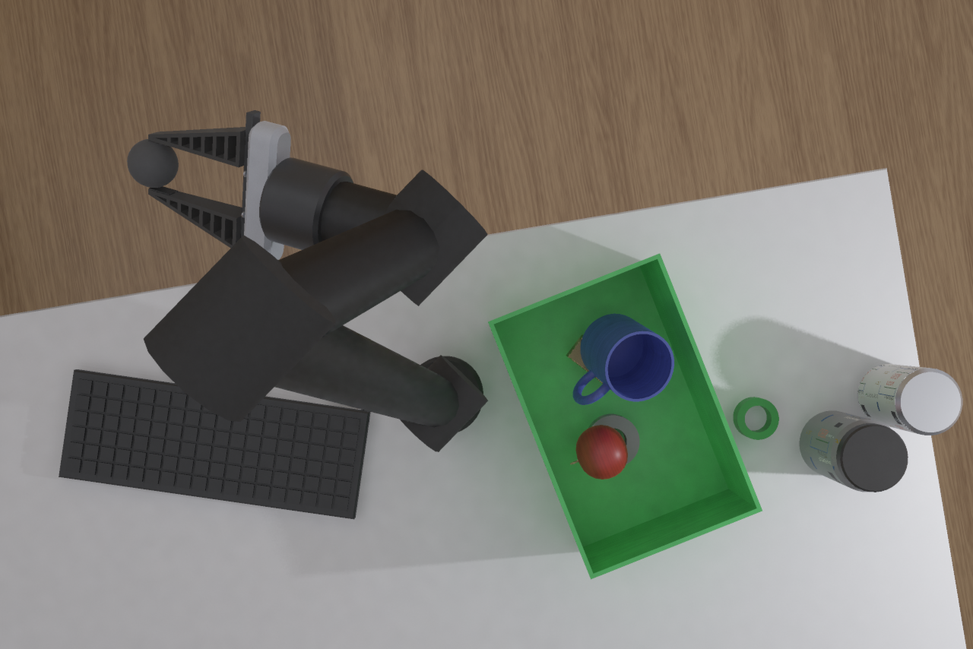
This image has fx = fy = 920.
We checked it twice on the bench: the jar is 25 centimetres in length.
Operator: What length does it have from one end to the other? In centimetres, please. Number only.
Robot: 25
